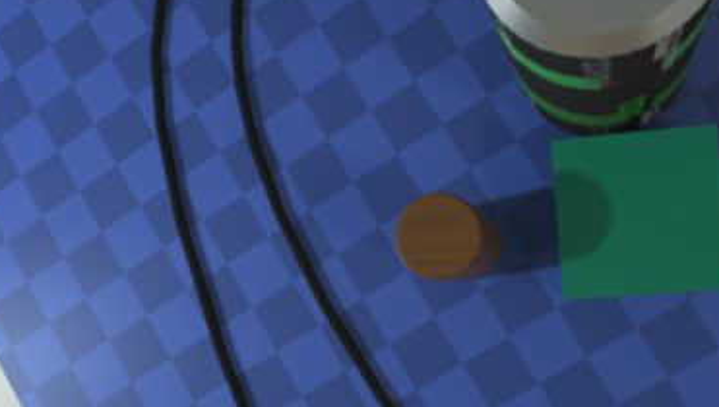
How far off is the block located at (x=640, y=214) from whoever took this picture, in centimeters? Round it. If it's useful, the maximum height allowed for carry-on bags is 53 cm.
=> 31 cm.
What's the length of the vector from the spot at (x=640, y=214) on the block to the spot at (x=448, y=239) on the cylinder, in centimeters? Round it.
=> Roughly 6 cm in a straight line.
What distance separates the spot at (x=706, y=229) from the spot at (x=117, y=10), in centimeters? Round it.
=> Approximately 22 cm.
